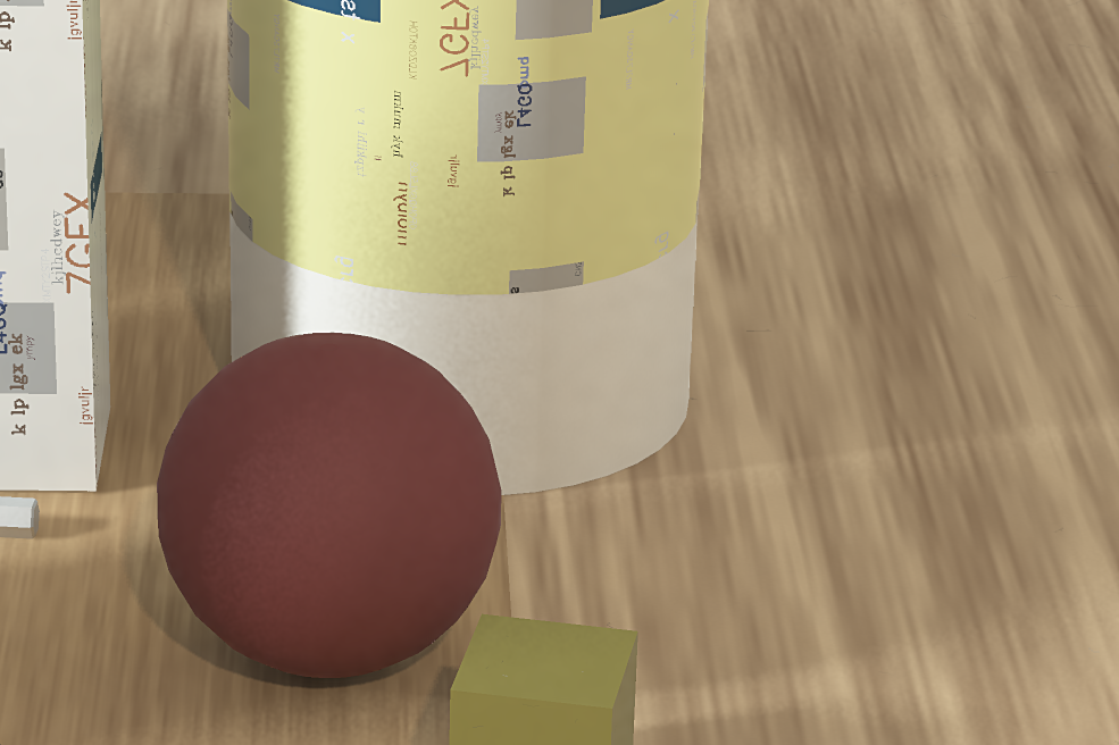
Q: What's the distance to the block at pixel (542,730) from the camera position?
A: Around 22.7 in
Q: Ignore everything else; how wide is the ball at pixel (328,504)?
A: Around 2.2 in
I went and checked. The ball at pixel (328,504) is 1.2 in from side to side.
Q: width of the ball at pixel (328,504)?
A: 1.2 in
